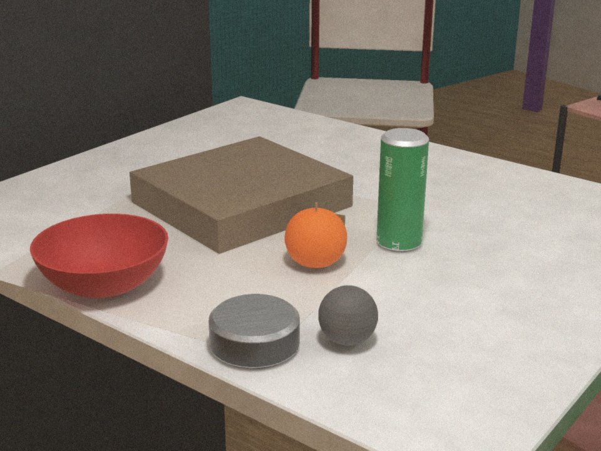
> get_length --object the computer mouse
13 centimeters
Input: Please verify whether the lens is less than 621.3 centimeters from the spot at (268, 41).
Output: Yes
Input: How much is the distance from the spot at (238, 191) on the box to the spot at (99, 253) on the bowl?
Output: About 18.3 centimeters
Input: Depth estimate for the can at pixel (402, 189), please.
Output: About 100.7 centimeters
